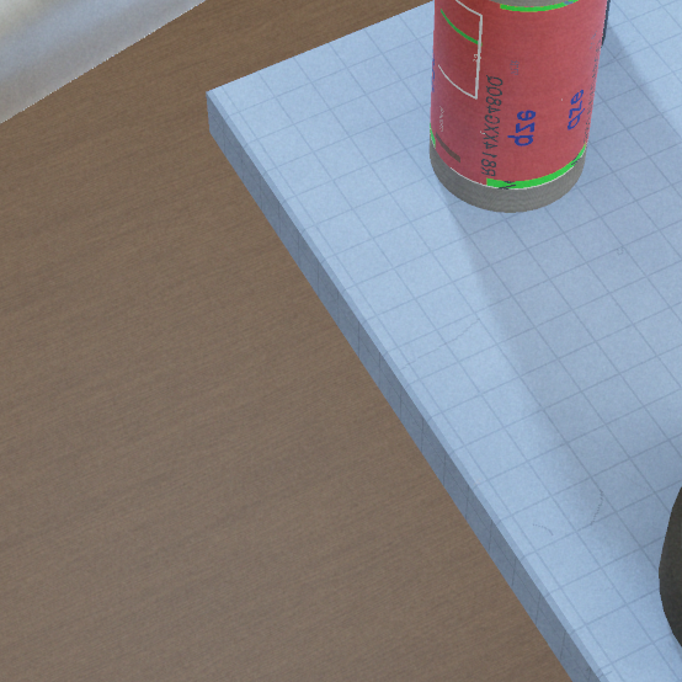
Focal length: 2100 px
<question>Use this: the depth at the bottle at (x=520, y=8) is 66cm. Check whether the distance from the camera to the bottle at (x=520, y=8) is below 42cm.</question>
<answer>Nope</answer>
